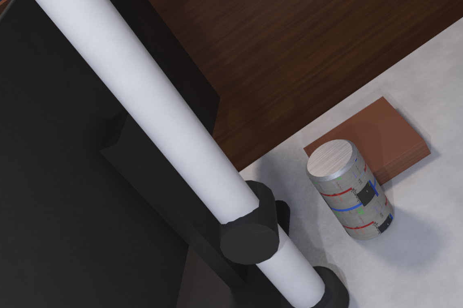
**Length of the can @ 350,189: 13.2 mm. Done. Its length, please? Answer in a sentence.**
That 13.2 mm doesn't fit this picture. I'd estimate 13.2 cm.

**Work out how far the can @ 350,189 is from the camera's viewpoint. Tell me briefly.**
Somewhere near 74 cm.

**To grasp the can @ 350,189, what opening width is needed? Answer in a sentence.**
It's about 6.4 cm across.

